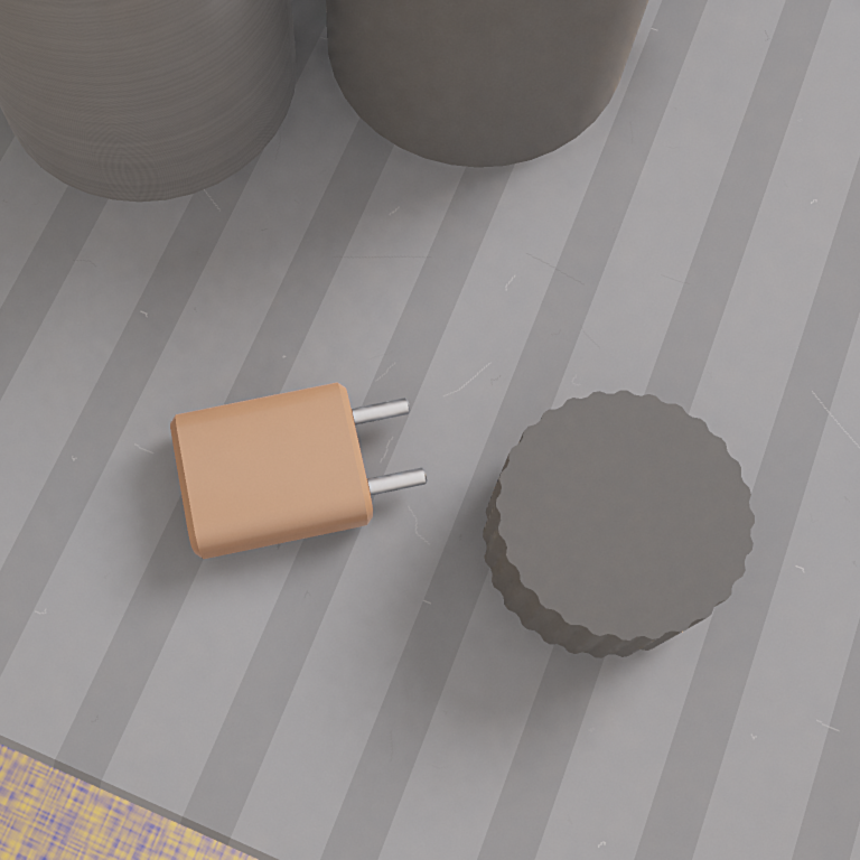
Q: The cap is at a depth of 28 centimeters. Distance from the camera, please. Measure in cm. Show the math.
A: Distance ~ 28.0 cm (from the question)
There's nothing to calculate: the depth is 28.0 cm.
